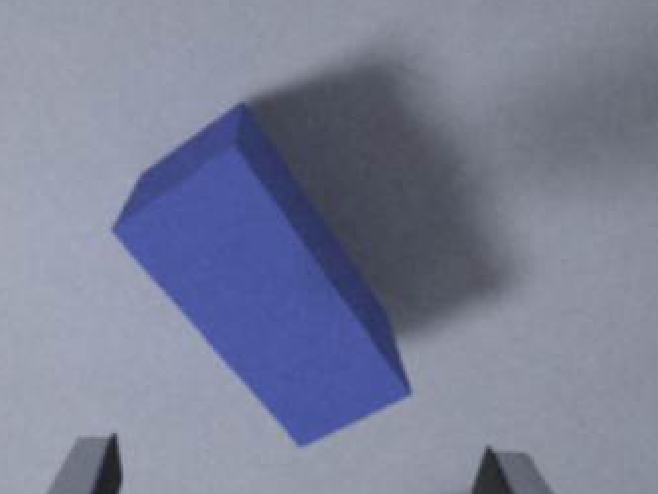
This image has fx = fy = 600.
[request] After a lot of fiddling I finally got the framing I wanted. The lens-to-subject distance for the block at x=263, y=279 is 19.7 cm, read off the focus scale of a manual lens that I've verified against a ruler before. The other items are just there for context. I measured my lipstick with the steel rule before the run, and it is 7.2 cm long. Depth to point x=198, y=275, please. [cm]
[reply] 19.4
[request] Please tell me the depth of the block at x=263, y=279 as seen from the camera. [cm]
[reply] 19.7
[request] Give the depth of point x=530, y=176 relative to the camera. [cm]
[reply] 25.2
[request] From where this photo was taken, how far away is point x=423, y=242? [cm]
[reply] 26
